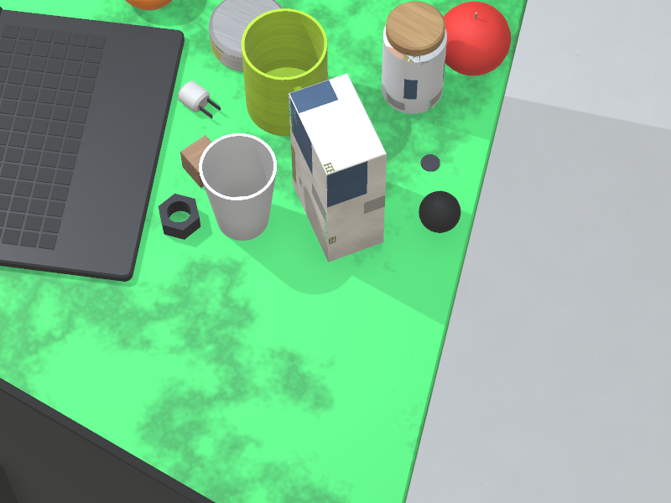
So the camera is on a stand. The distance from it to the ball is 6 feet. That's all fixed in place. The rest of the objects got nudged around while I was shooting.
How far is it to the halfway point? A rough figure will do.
3 feet
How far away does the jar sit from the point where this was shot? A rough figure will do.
6 feet
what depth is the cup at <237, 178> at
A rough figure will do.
6 feet
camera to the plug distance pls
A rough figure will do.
6 feet
